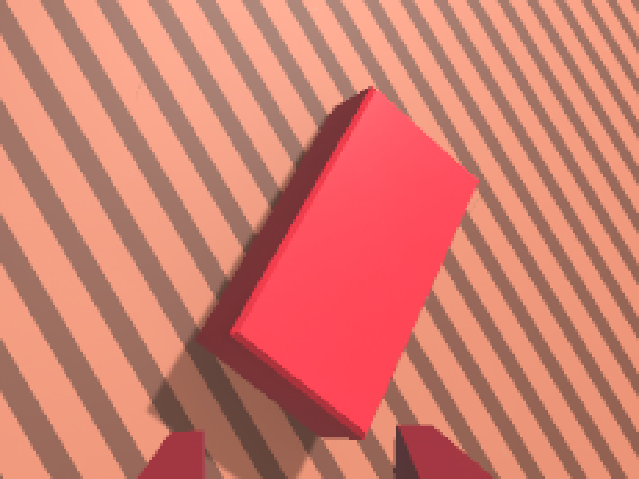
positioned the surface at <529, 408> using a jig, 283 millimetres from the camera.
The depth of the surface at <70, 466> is 195 millimetres.
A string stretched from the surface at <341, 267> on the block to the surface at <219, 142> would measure 52 millimetres.
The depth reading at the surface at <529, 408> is 283 millimetres.
